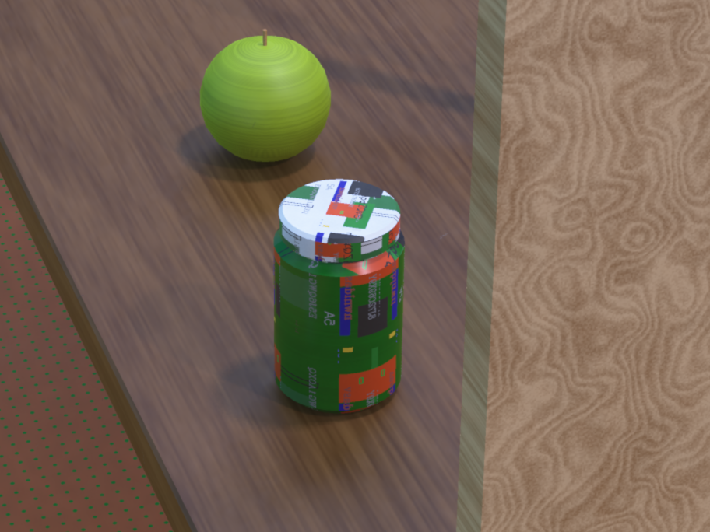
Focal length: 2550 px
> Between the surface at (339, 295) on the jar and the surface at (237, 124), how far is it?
258 mm
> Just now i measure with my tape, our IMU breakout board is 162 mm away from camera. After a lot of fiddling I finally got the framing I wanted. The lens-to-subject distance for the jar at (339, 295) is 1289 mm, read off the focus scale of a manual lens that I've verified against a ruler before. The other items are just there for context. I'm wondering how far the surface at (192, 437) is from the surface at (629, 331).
560 mm
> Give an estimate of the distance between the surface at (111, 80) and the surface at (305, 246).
396 mm
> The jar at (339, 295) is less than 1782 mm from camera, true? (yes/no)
Yes
